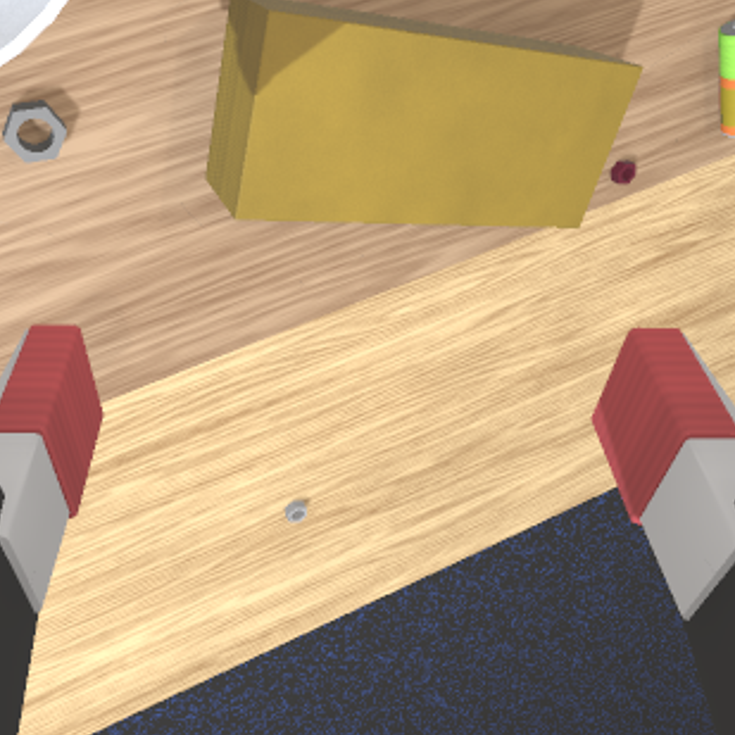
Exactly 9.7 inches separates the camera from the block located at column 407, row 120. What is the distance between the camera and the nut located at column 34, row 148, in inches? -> 8.9 inches.
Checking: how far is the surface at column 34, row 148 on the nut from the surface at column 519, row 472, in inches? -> 14.2 inches.
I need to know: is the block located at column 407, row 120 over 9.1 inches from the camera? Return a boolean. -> True
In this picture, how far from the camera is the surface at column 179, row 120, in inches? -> 9.8 inches.
